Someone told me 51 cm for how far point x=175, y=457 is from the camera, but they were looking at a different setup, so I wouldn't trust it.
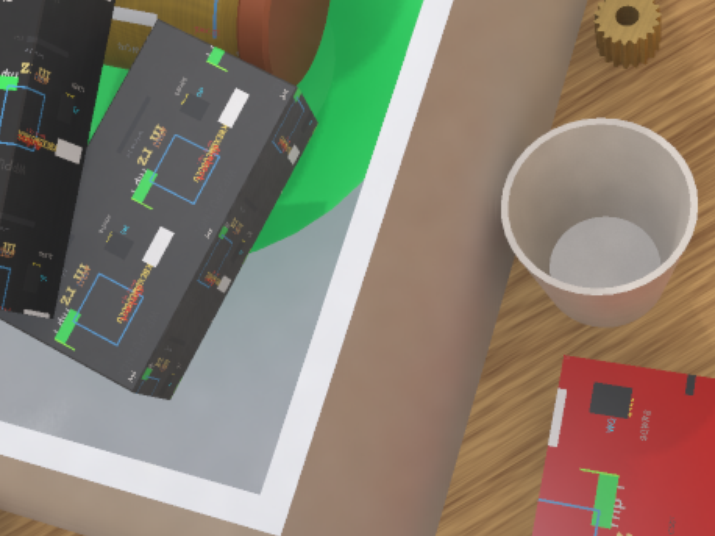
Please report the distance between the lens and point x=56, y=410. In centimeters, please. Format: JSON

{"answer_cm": 67.2}

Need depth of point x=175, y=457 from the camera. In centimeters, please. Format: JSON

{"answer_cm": 65.1}

